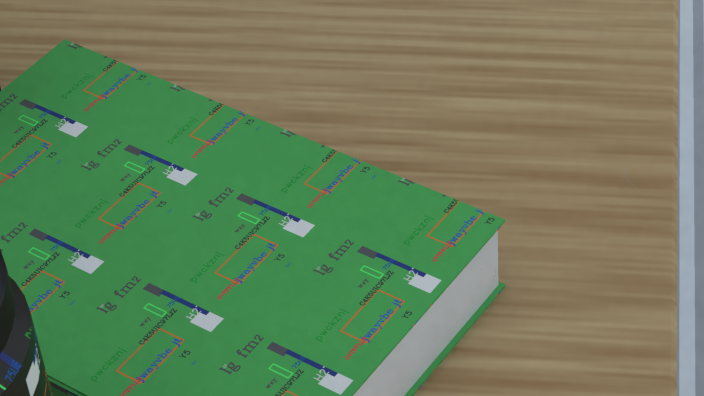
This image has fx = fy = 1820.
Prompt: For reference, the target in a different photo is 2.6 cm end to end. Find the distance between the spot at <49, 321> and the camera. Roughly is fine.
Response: Around 58 cm.

